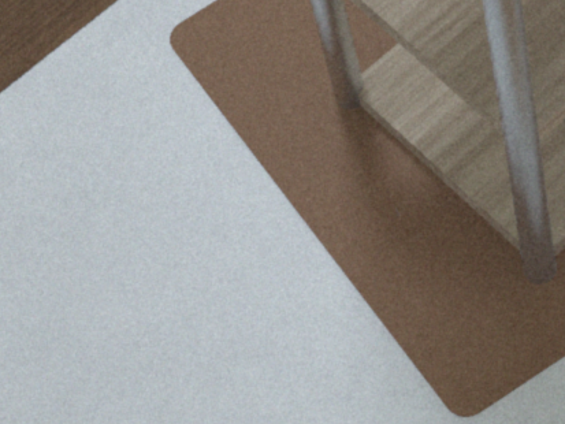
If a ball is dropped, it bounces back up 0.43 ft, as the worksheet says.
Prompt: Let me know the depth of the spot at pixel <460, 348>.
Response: 5.7 ft

